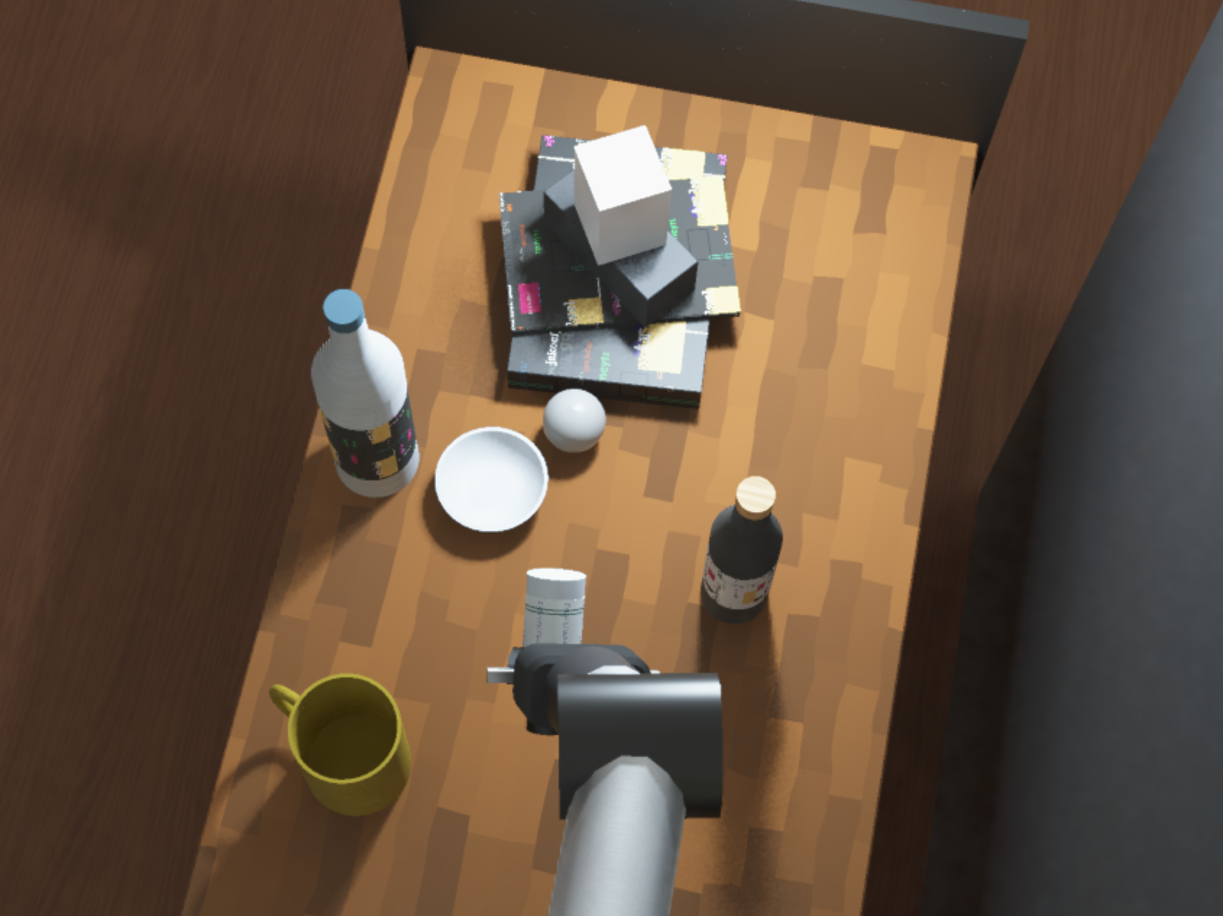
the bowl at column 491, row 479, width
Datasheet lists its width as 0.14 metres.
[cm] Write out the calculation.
True size = 14.0 cm (as stated)
Answer: 14.0 cm
